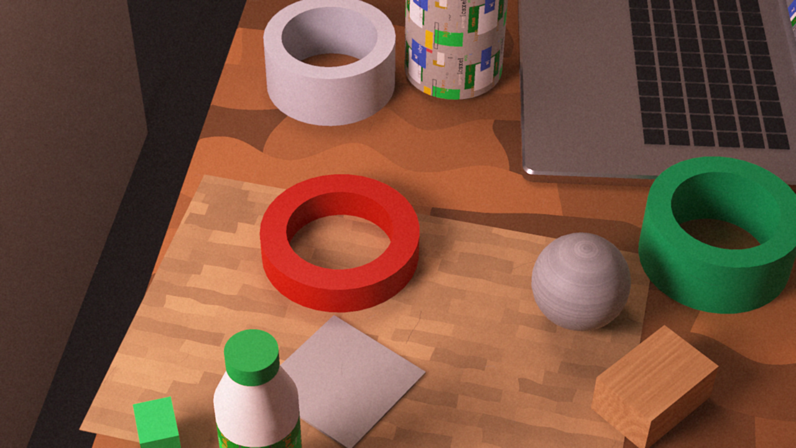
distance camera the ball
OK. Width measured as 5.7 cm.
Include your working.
Physical size ≈ 5.7 cm (as stated)
Edges: (532, 281), (630, 281)
Size in the image = 630 - 532 = 98 px
Focal length ≈ 1410 px
Depth = focal length × physical size / size in the image = 1410 × 5.7 / 98 = 82.0 cm
